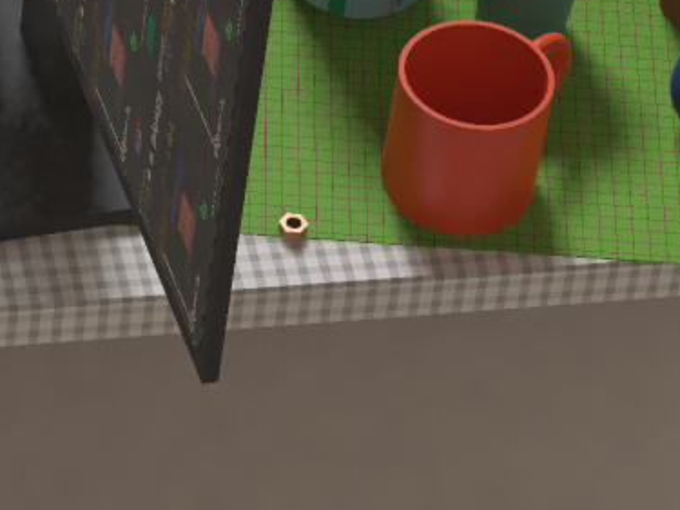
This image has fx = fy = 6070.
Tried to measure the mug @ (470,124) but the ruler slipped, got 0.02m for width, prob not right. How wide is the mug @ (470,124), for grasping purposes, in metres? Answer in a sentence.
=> The width of the mug @ (470,124) is 0.08m.
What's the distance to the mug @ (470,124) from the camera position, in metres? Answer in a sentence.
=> The distance between the lens and the mug @ (470,124) is 3.05m.
